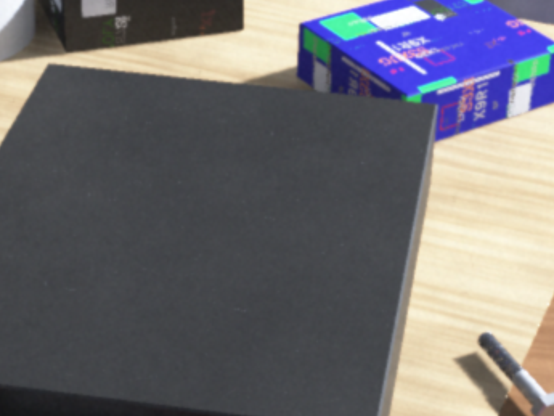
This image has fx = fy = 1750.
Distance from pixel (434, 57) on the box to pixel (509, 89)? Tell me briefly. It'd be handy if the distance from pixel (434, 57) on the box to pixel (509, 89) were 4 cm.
About 3 cm.

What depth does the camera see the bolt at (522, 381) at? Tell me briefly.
Around 56 cm.

